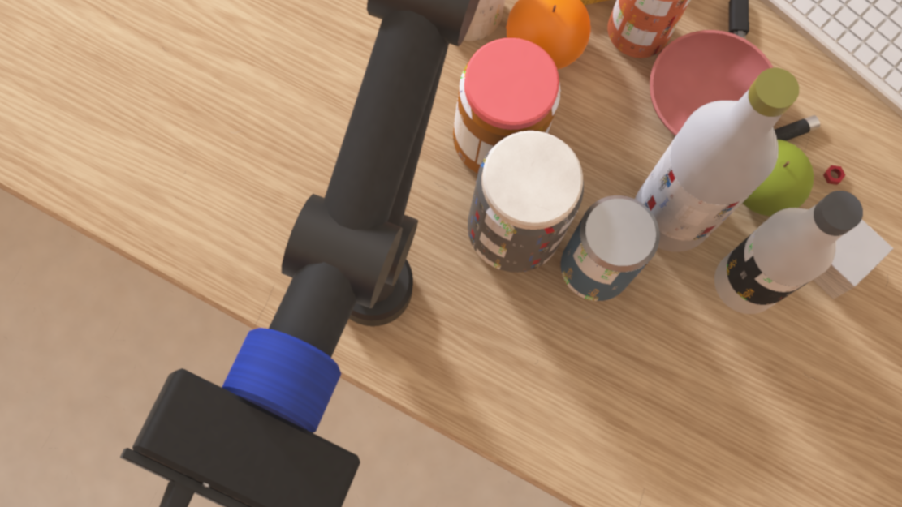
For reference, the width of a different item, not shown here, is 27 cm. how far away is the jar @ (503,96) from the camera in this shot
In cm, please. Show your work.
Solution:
Physical size ≈ 10.8 cm
Edge pixels: (453, 124), (555, 66)
Apparent size = √((555 − 453)² + (124 − 66)²) = 117 px
Focal length ≈ 1120 px
Distance = focal length × physical size ÷ apparent size = 1120 × 10.8 ÷ 117 = 103.4 cm
